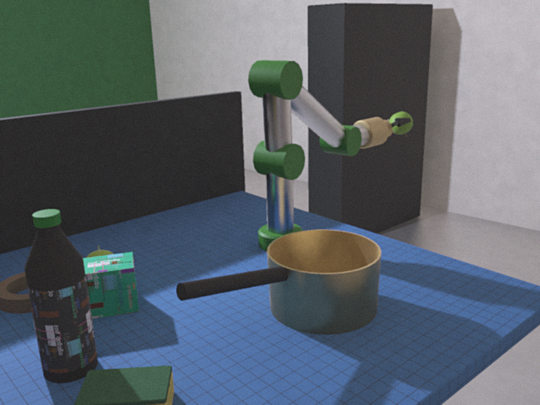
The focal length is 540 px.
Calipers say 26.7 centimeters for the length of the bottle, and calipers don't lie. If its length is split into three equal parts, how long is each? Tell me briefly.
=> That would be 8.9 centimeters.
